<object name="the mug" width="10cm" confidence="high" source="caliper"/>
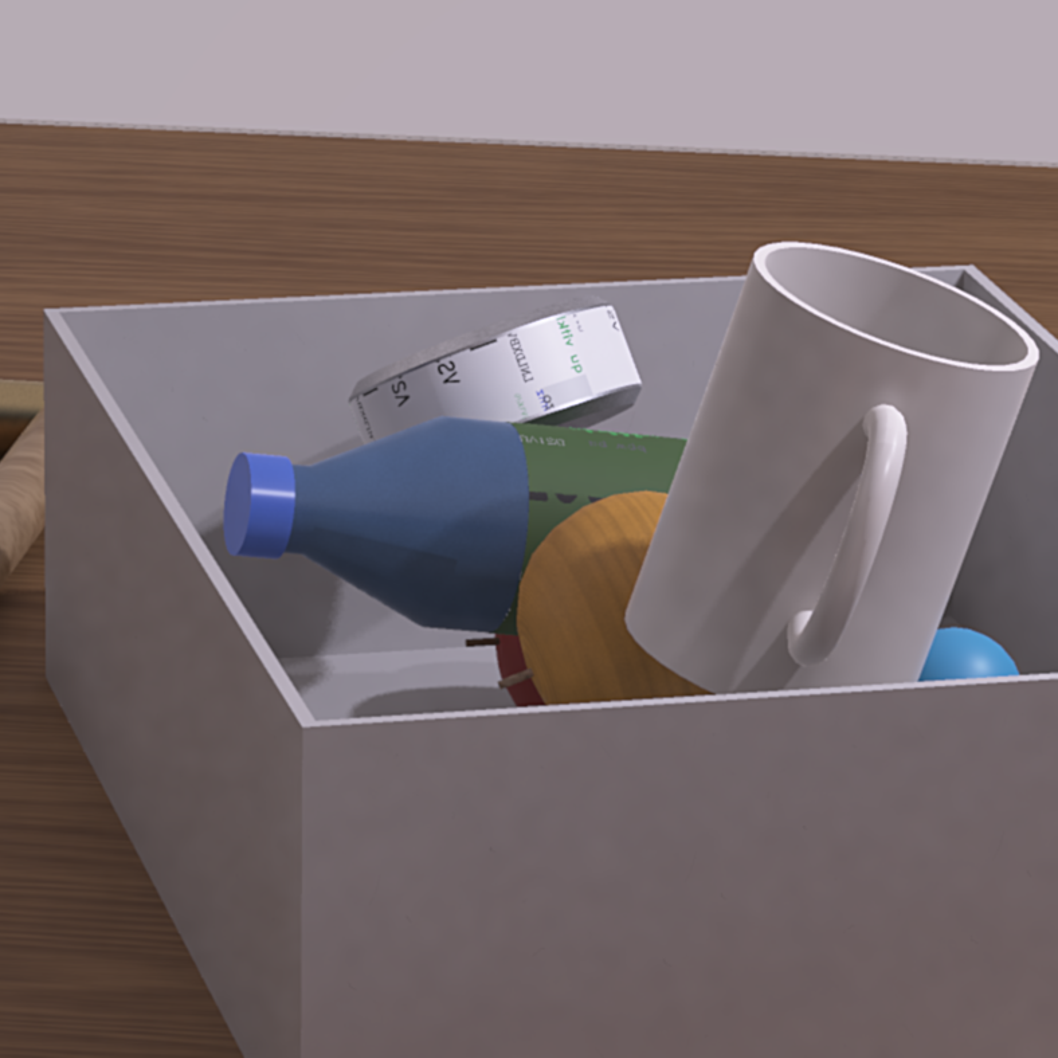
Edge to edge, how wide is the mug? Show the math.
Actual size = 10.0 cm (as stated)
There's nothing to calculate: the width is 10.0 cm.
